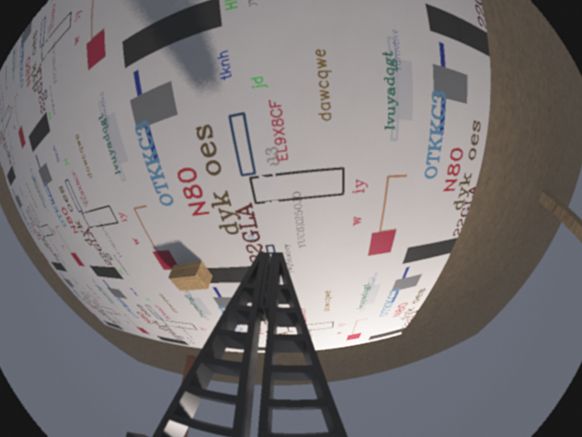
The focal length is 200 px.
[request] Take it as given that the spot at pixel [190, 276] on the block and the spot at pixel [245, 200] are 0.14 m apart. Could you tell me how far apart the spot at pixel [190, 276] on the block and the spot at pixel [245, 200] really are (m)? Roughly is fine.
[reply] 0.14 m
